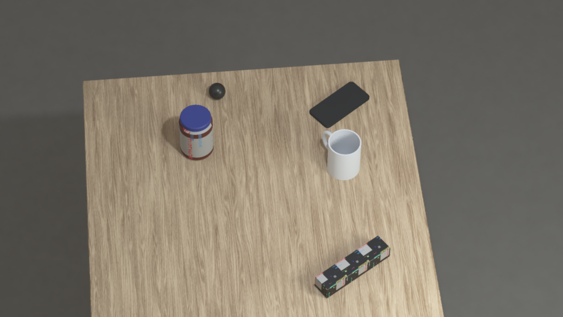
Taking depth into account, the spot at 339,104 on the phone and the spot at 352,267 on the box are 0.5 metres apart.
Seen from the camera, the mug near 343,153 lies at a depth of 4.4 metres.
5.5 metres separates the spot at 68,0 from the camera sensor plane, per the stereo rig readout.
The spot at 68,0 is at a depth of 5.5 metres.
